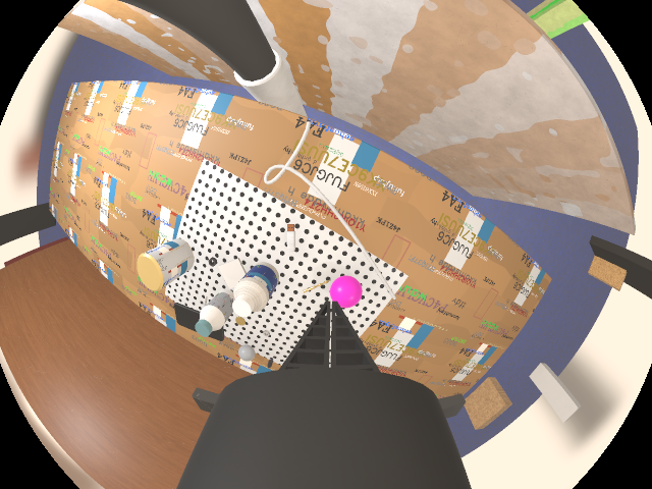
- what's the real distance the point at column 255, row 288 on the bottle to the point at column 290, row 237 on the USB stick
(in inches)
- That's roughly 4.2 in.
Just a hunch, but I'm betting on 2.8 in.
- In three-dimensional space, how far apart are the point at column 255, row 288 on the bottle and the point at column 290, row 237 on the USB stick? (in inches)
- About 4.2 in.
